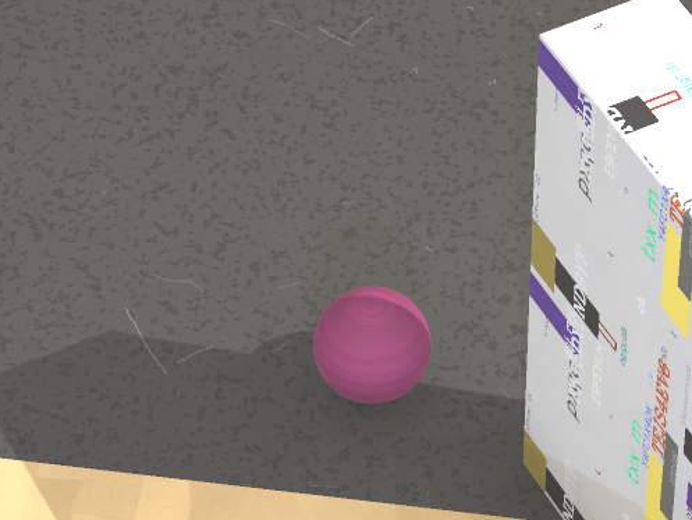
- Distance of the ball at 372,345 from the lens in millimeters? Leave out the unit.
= 1132
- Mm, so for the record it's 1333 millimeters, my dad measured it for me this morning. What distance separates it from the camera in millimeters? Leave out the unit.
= 1333
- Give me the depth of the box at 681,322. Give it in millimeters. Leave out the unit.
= 1163
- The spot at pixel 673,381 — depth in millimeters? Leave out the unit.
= 1186
